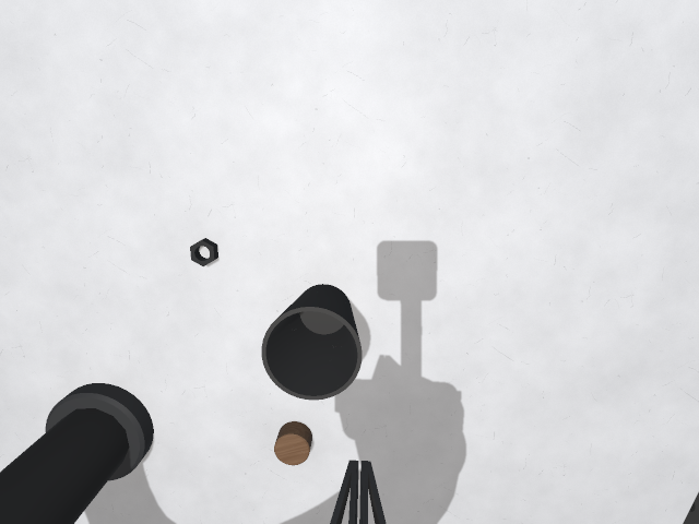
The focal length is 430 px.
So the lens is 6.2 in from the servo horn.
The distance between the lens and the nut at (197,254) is 13.9 in.
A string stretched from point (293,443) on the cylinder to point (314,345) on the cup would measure 3.8 in.
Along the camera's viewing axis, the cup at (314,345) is 13.8 in out.
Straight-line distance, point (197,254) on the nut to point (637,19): 14.7 in.
